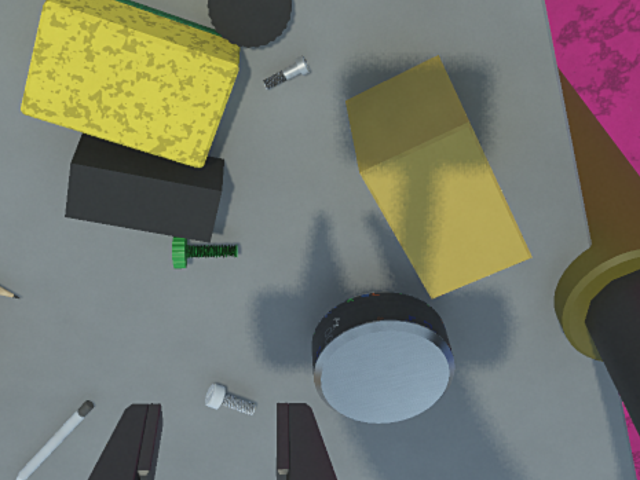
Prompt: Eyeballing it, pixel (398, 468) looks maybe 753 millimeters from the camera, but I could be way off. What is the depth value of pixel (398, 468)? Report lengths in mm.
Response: 593 millimeters from the camera.

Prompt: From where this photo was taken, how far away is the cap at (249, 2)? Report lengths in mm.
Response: I'd estimate 371 millimeters.

